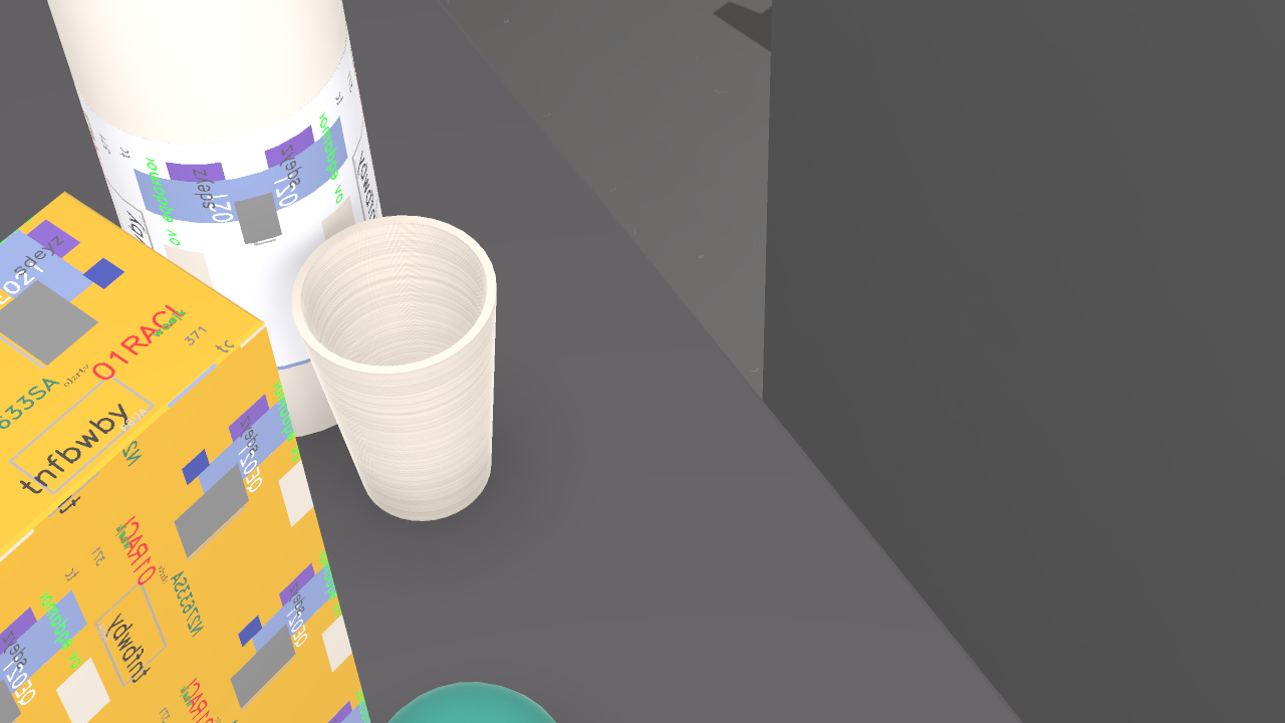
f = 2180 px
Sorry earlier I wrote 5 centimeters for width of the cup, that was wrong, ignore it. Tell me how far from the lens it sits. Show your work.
Actual span ≈ 6.0 cm
Endpoints: (312, 365), (493, 370)
Apparent span = sqrt((493 - 312)^2 + (370 - 365)^2) = 181 px
Depth = focal length * actual span / apparent span = 2180 * 6.0 / 181 = 72.3 cm
